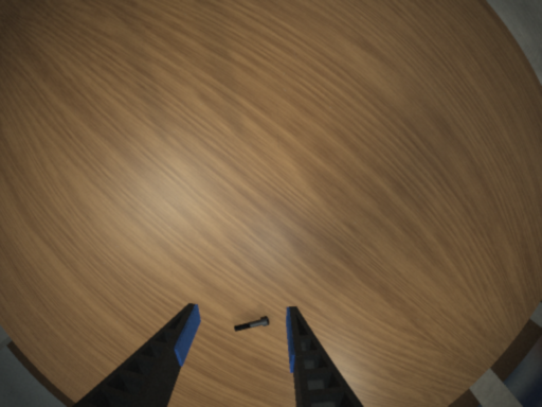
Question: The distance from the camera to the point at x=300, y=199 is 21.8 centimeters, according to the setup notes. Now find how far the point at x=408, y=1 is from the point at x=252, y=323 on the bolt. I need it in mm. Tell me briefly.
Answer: Straight line: 430 mm.

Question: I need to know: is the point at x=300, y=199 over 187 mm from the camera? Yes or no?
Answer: Yes

